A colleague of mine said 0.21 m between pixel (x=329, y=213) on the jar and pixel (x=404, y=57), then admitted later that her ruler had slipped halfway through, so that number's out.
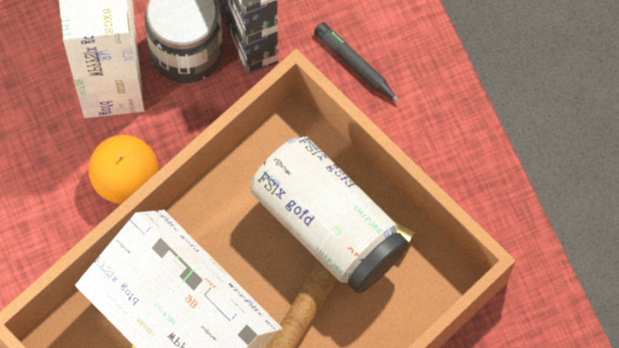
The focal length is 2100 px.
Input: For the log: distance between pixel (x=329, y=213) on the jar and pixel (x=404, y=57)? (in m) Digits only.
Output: 0.24
